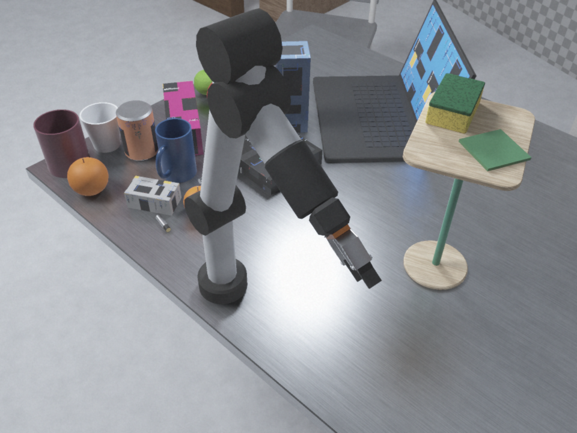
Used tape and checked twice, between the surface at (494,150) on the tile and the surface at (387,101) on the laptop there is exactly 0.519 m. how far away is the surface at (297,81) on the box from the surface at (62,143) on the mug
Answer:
0.412 m
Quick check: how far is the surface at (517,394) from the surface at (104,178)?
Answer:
0.691 m
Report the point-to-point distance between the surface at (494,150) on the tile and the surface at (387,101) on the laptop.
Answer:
0.519 m
